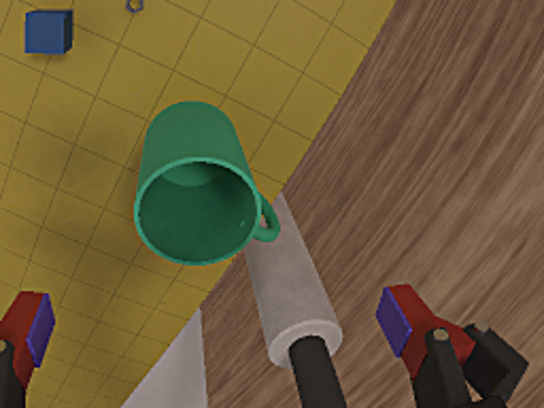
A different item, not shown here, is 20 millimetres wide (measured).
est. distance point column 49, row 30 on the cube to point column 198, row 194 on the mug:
177 millimetres
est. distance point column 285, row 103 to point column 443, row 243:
384 millimetres
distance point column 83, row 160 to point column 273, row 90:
171 millimetres
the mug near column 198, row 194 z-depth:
352 millimetres
